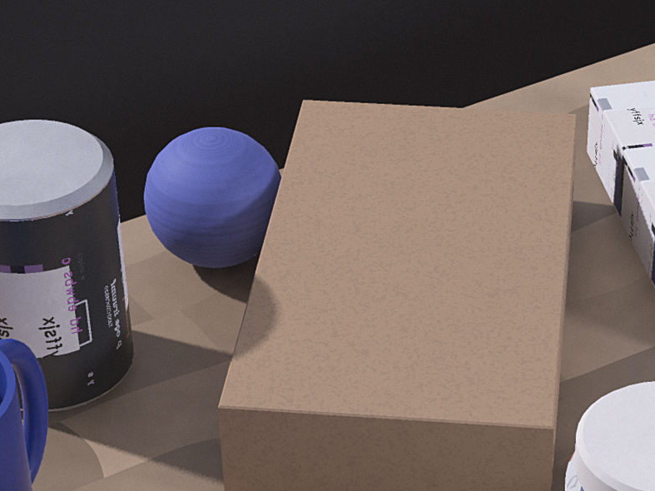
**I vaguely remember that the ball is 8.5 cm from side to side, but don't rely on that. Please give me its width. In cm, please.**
6.1 cm

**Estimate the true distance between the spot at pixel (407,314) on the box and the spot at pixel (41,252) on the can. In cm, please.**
15.6 cm

